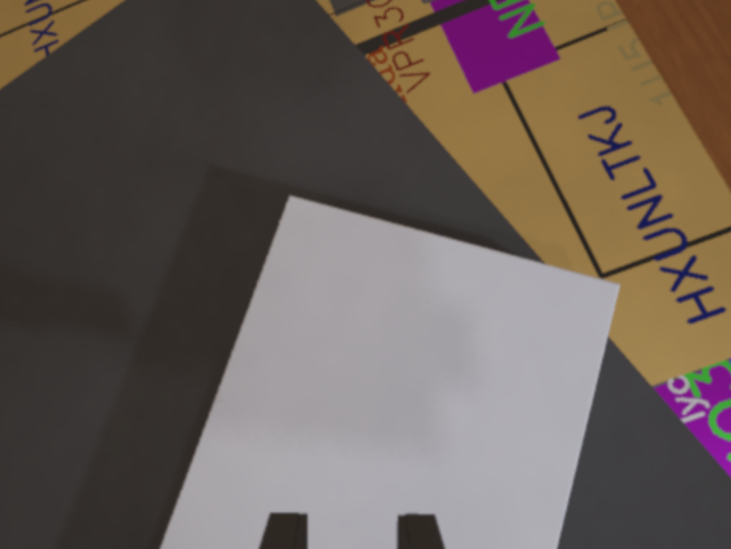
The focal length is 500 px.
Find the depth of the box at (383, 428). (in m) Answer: Approximately 0.184 m.
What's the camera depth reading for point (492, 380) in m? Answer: Approximately 0.183 m.
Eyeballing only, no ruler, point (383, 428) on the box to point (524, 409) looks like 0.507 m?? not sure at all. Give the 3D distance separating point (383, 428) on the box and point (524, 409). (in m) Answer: Approximately 0.051 m.
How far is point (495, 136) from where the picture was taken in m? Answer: Approximately 0.246 m.
